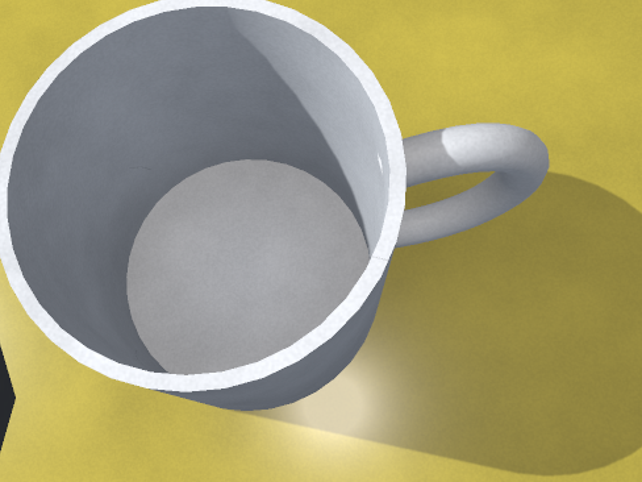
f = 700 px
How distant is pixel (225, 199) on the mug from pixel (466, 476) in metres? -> approx. 0.107 meters
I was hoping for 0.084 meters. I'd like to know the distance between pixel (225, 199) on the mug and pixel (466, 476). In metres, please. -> approx. 0.107 meters
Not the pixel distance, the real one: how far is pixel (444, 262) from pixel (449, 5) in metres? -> approx. 0.087 meters
